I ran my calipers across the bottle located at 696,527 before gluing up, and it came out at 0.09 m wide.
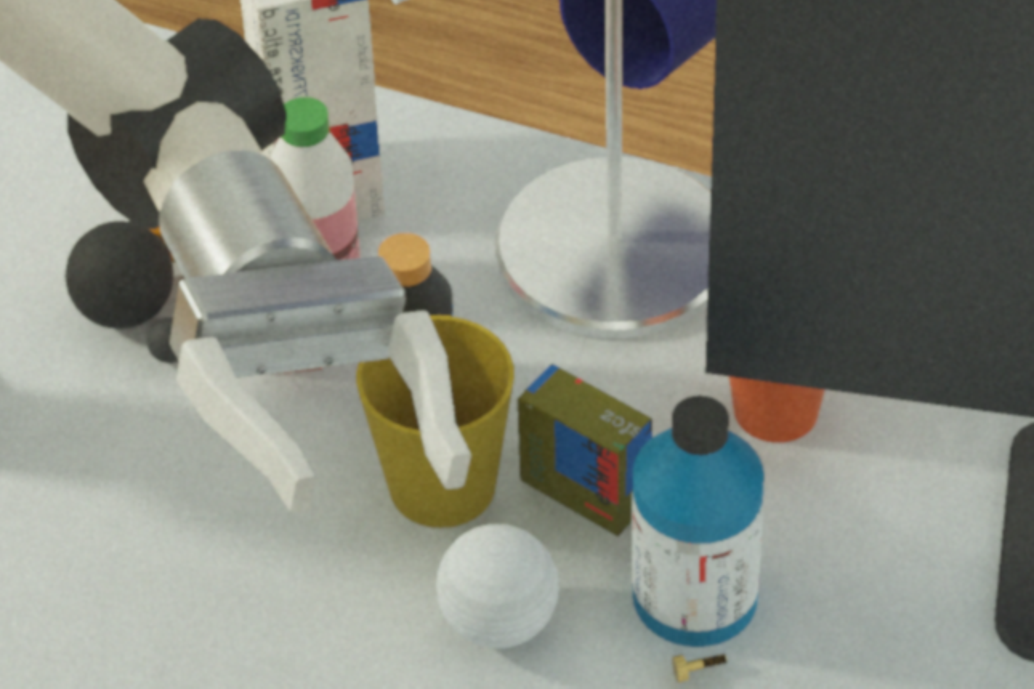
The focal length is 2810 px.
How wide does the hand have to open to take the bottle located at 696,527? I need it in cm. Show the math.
Real size = 9.0 cm (from the question)
No estimate is needed, so the answer is 9.0 cm.
